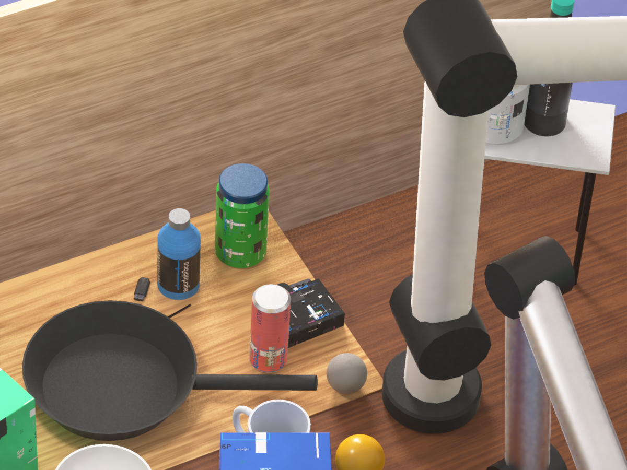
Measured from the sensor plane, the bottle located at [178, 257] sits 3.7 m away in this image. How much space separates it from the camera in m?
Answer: 3.7 m
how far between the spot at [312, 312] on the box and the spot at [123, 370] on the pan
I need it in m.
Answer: 0.28 m
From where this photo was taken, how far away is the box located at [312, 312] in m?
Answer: 3.72 m
